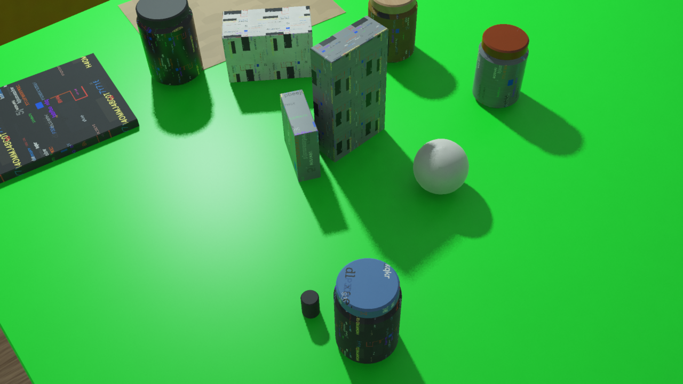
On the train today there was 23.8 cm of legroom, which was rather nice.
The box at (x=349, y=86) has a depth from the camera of 87.8 cm.
